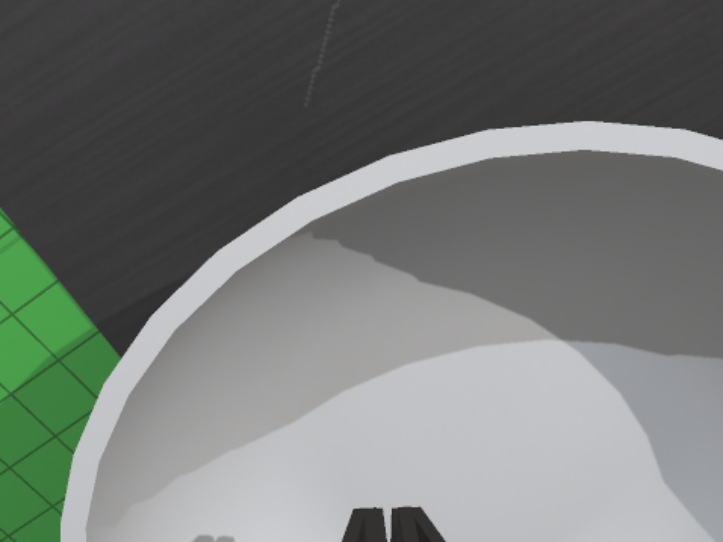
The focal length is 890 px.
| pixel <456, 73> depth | 12 cm |
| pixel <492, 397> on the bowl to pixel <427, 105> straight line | 5 cm |
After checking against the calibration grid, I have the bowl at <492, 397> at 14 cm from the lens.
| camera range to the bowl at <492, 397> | 14 cm |
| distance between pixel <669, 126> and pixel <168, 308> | 8 cm |
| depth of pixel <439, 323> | 13 cm |
